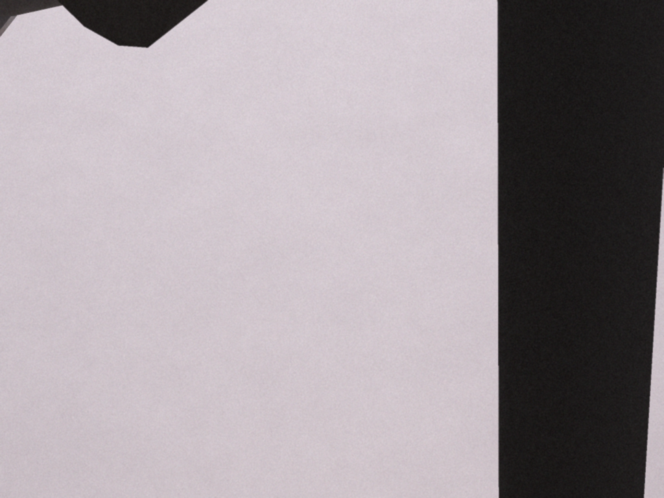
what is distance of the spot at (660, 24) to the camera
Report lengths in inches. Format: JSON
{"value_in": 34.6}
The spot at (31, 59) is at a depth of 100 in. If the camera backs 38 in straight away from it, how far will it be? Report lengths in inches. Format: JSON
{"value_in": 138}
